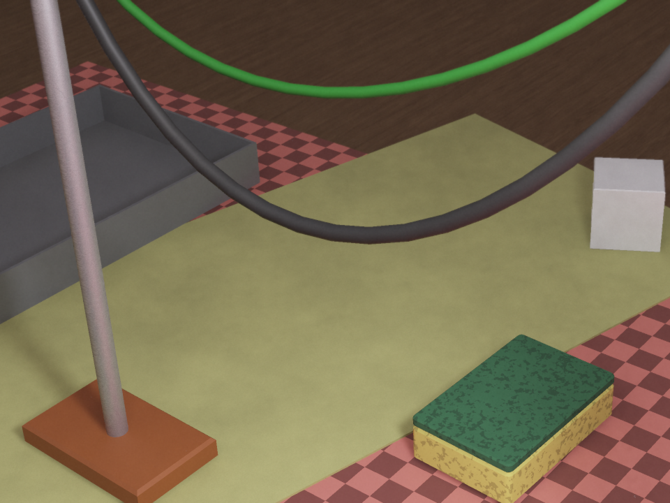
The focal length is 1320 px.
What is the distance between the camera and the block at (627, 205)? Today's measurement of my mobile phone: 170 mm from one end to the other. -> Maybe 900 mm.
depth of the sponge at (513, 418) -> It's roughly 720 mm from the lens.
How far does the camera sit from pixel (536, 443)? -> It's about 701 mm away.
